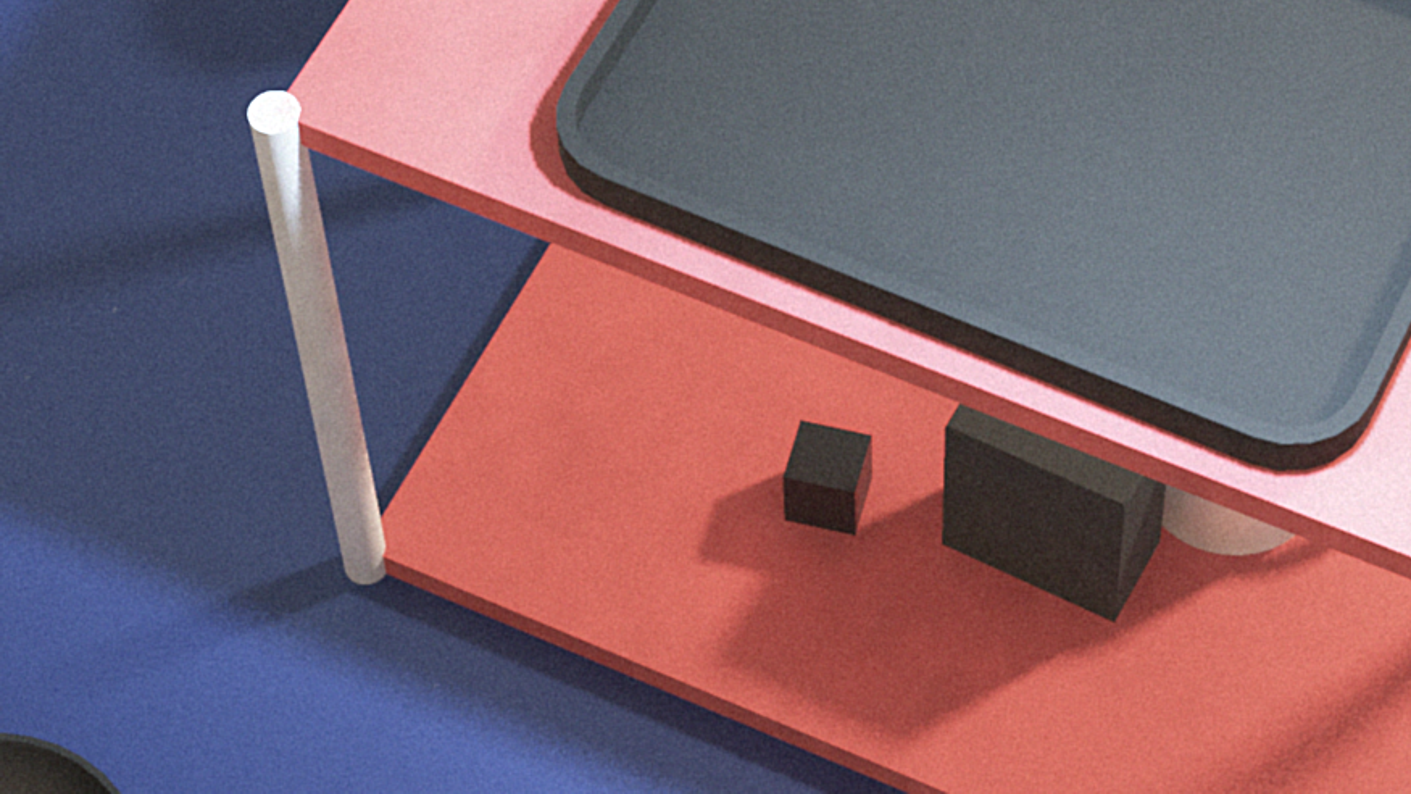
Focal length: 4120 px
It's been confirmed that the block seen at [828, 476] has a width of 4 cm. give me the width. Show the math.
Actual span ≈ 4.0 cm (from the question)
There's nothing to calculate: the width is 4.0 cm.
